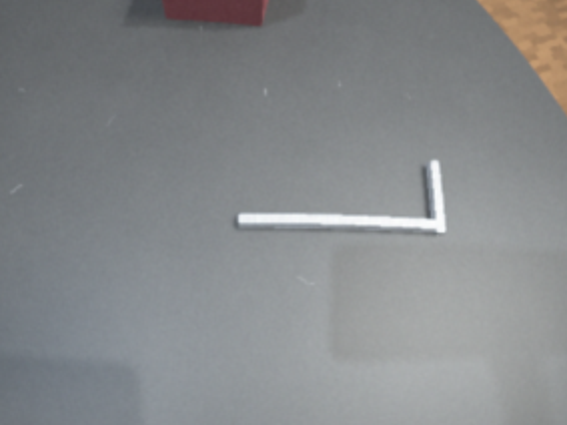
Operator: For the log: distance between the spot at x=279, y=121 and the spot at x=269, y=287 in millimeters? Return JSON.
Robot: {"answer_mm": 57}
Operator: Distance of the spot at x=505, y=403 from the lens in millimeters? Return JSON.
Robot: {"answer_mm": 124}
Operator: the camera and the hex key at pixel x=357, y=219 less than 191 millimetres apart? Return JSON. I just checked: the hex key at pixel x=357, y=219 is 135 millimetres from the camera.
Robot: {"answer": true}
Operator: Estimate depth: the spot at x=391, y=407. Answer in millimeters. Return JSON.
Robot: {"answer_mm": 122}
